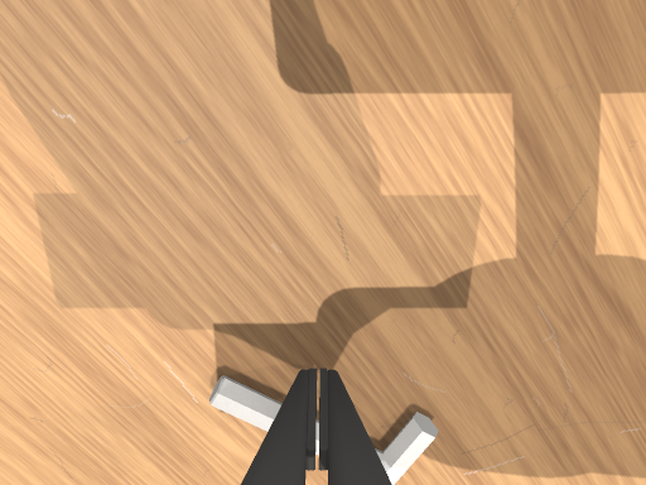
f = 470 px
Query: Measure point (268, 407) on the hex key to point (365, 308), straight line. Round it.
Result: 3 centimeters
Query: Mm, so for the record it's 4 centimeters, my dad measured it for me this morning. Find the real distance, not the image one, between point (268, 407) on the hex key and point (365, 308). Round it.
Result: 4 centimeters
